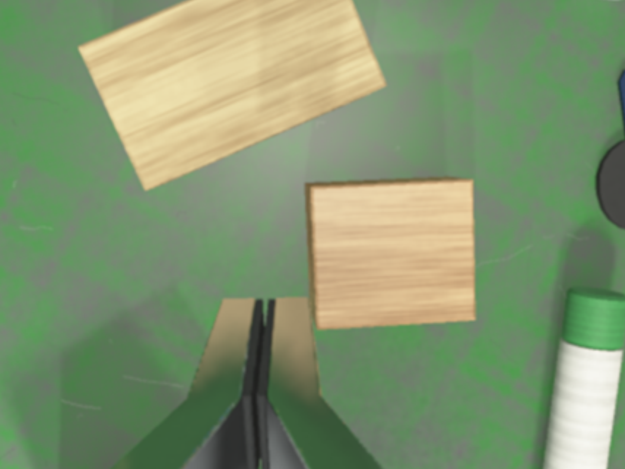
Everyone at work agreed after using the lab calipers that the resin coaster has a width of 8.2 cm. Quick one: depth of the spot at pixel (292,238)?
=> roughly 21 cm
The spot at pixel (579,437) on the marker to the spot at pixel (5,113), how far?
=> roughly 17.8 cm
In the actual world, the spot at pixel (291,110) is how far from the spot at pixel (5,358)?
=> roughly 10.8 cm
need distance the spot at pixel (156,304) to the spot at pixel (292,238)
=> roughly 4.2 cm
